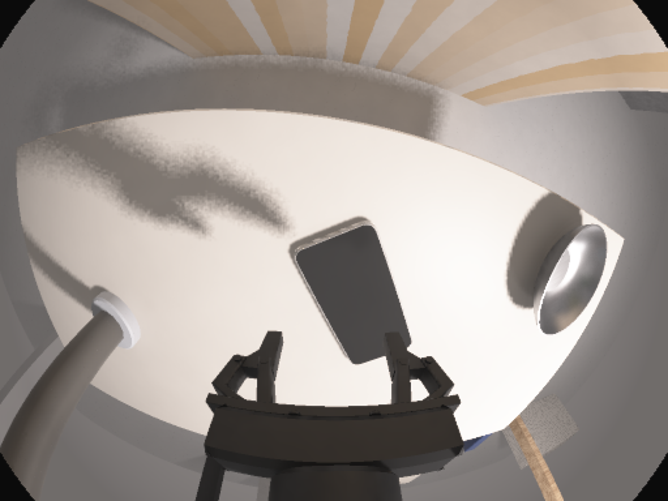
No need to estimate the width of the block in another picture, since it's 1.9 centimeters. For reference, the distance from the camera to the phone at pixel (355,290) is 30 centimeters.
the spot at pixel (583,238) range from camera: 27.3 centimeters
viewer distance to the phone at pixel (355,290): 30 centimeters
